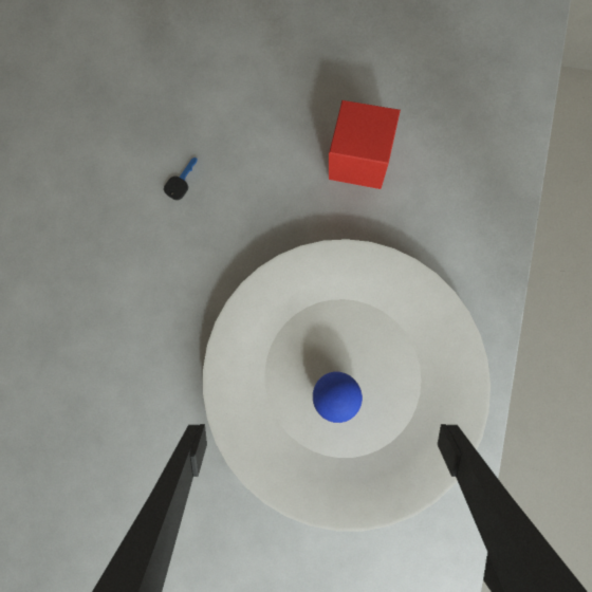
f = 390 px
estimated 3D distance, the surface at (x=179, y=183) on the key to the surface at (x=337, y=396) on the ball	26.6 centimeters
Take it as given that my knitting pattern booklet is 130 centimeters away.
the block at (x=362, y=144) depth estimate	34.4 centimeters
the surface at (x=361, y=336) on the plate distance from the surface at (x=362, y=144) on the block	17.2 centimeters
